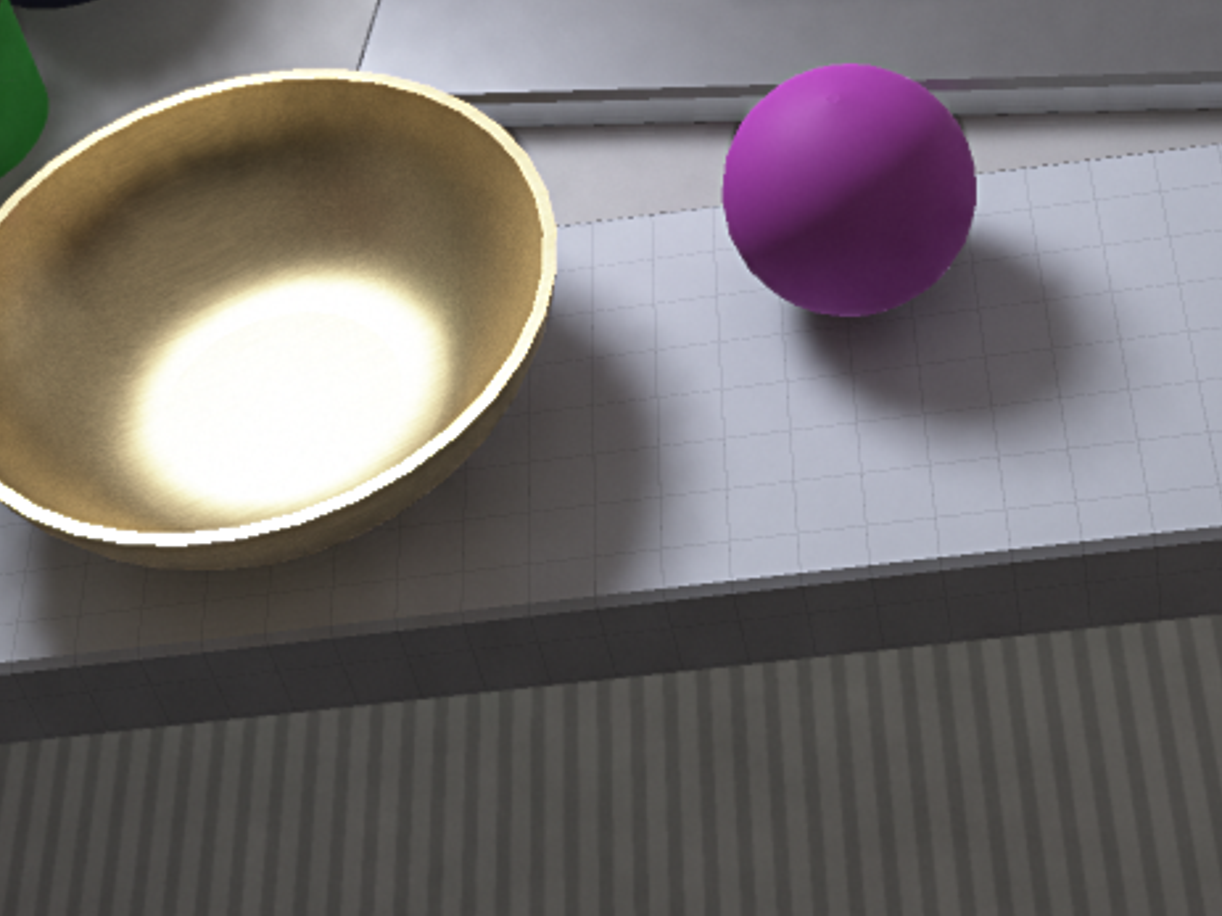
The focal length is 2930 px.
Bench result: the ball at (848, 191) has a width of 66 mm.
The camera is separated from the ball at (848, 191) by 751 mm.
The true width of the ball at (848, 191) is 66 mm.
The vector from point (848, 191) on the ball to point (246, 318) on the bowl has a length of 188 mm.
